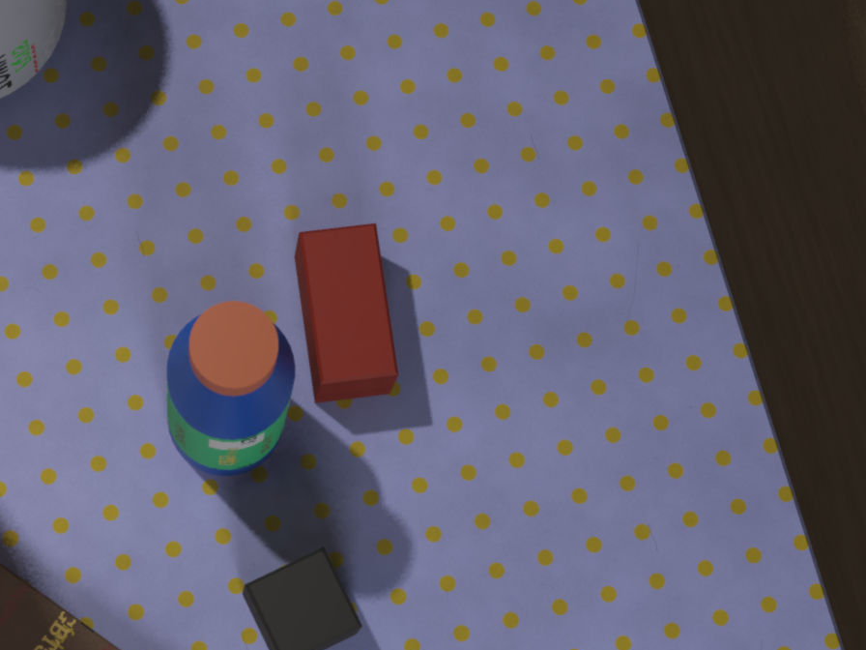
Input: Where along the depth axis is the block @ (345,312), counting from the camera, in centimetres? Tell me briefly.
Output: The camera is 86.5 centimetres from the block @ (345,312).
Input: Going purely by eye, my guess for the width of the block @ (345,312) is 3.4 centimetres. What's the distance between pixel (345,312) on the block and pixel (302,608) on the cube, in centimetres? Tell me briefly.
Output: Around 11.3 centimetres, point to point.
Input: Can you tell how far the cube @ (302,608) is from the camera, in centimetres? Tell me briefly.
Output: It's 84.5 centimetres away.
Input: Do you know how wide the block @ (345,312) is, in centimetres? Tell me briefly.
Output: Something like 3.3 centimetres.
